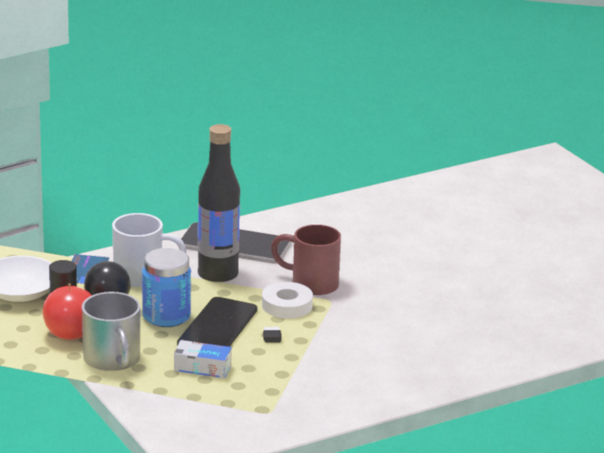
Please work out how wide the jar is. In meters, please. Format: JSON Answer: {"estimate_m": 0.07}
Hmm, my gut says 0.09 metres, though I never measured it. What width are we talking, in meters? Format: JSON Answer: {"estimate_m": 0.07}
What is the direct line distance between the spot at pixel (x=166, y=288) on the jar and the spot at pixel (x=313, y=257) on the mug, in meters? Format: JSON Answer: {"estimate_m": 0.23}
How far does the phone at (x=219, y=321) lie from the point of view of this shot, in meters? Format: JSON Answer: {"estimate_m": 2.99}
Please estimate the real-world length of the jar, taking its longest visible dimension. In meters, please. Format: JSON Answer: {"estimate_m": 0.11}
